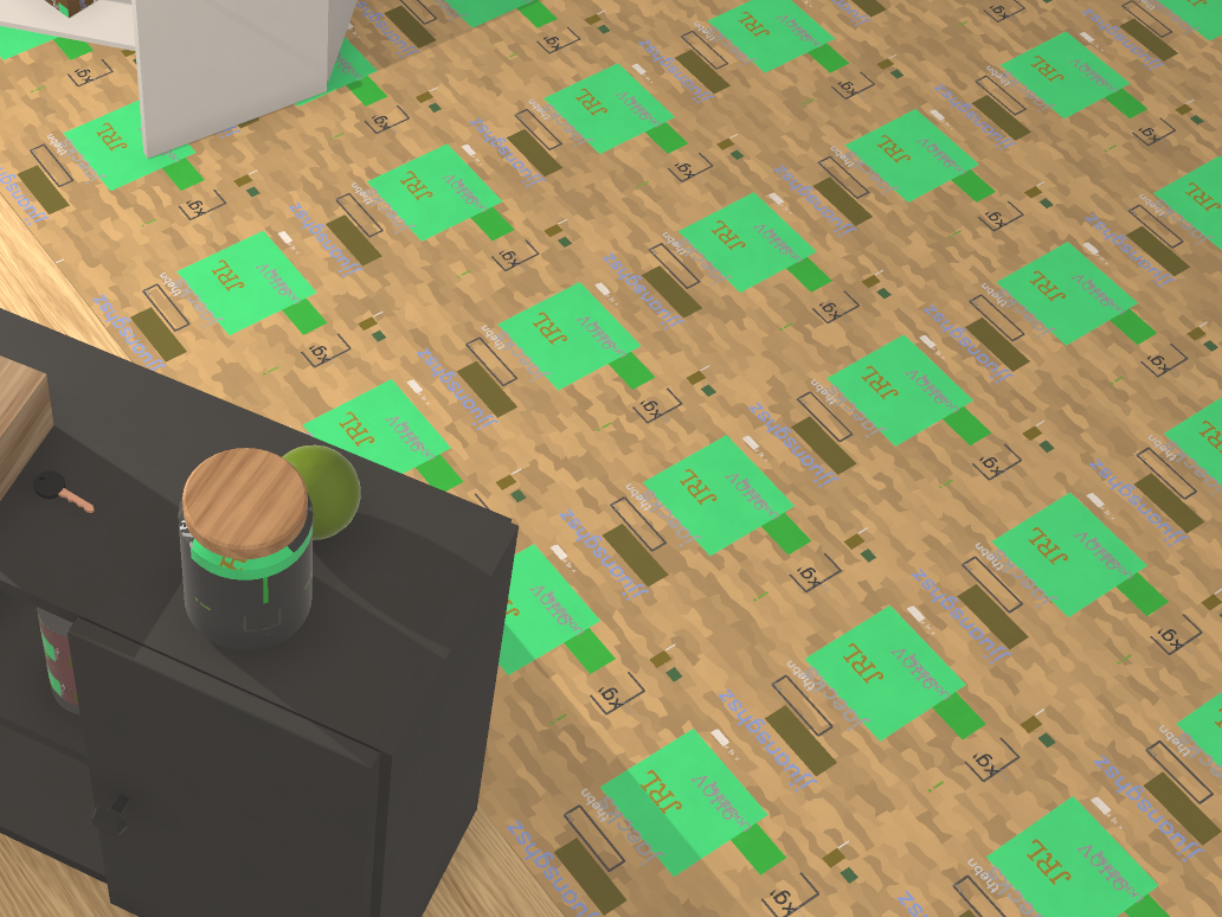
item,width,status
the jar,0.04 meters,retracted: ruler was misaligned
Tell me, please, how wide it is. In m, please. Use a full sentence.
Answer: The span of the jar from edge to edge is 0.08 meters.
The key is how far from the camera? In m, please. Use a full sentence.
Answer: The distance between the lens and the key is 1.54 meters.
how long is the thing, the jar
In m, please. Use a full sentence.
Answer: The true length of the jar, not its pixel size, is 0.14 meters.
